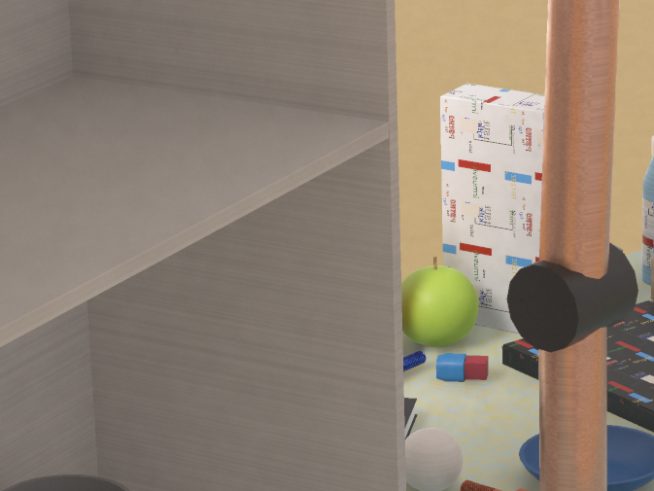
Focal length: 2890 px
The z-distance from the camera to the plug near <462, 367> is 2.1 metres.
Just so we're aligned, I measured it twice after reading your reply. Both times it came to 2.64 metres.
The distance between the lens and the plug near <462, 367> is 2.64 metres.
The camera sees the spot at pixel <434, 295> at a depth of 2.7 metres.
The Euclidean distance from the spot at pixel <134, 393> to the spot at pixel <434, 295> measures 0.48 metres.
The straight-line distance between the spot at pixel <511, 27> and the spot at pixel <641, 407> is 5.71 metres.
